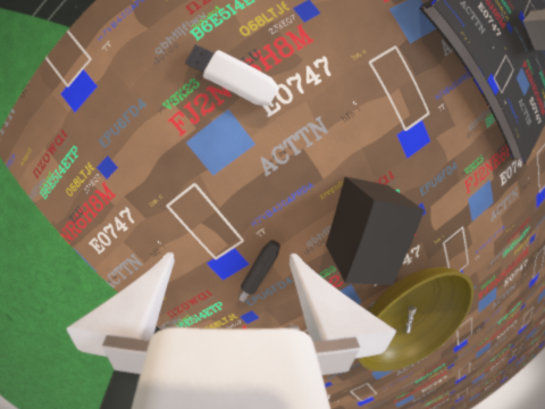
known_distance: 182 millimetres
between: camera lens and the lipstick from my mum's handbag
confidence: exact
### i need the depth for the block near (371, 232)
approx. 128 millimetres

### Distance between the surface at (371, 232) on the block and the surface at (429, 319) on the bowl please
approx. 162 millimetres

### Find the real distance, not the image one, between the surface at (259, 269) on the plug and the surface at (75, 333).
approx. 115 millimetres

